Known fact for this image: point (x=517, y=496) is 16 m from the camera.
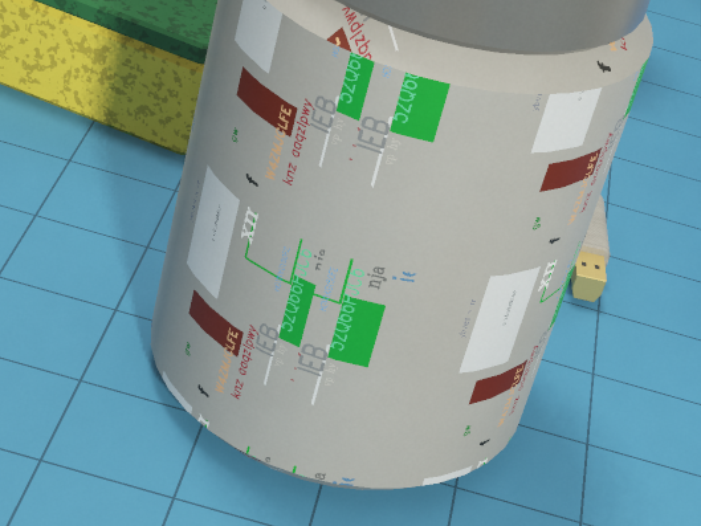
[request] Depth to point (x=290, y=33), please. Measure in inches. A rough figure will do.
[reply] 13 inches
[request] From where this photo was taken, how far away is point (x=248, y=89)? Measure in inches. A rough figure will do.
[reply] 14 inches
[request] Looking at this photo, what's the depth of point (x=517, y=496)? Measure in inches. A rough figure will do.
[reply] About 16 inches, going by the photo. Is 16 m a typo?
